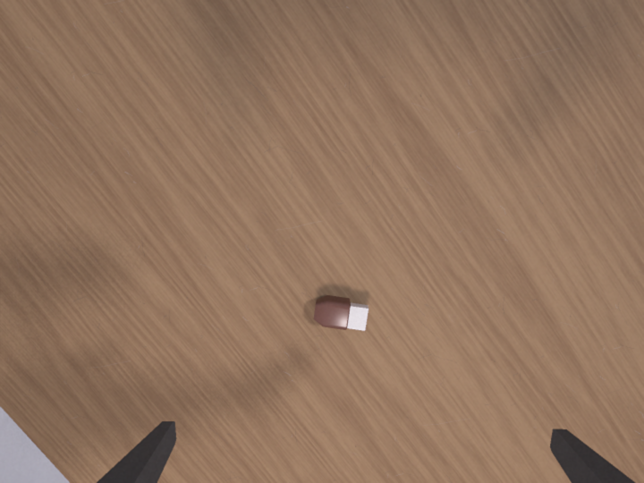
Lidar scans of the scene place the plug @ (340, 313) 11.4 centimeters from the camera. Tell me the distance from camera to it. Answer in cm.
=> 11.4 centimeters.
